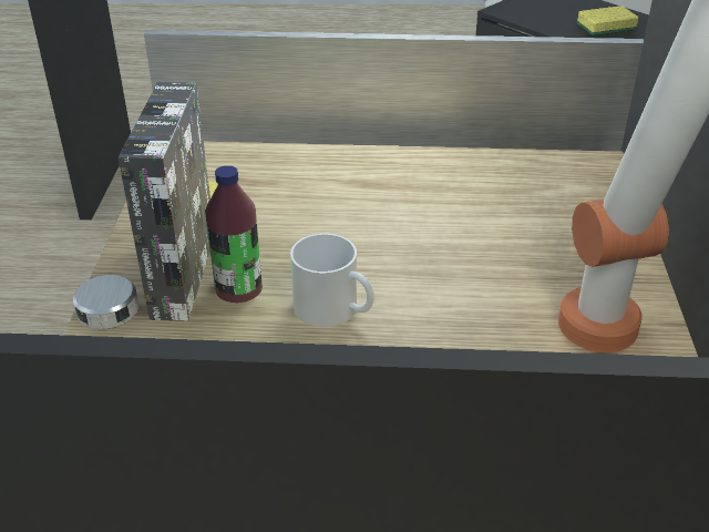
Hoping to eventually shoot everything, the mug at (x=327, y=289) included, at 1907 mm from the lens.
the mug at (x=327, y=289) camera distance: 1165 mm
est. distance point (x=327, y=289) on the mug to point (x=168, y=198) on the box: 237 mm
